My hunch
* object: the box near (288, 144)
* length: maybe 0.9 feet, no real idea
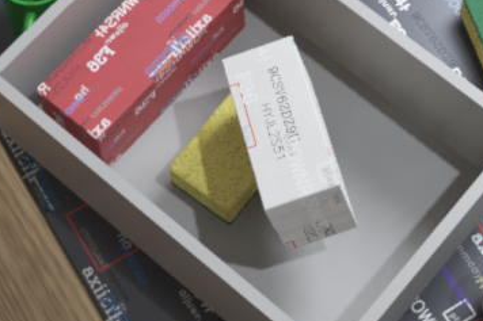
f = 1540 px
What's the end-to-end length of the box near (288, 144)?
0.5 feet
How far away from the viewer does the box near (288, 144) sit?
4 feet
